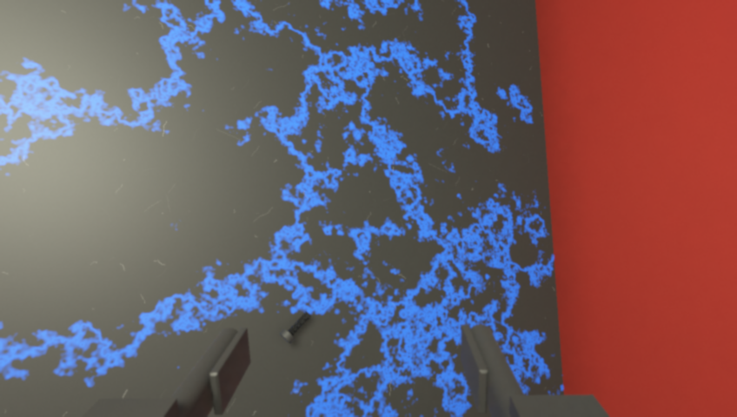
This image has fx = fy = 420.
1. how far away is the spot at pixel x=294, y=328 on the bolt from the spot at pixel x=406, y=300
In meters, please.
Measured in 3D, the distance from the spot at pixel x=294, y=328 on the bolt to the spot at pixel x=406, y=300 is 0.085 meters.
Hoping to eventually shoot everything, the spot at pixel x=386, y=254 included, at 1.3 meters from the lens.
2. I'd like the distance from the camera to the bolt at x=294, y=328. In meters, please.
The z-distance from the camera to the bolt at x=294, y=328 is 0.263 meters.
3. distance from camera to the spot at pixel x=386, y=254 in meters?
Relative to the camera, the spot at pixel x=386, y=254 sits at a depth of 0.303 meters.
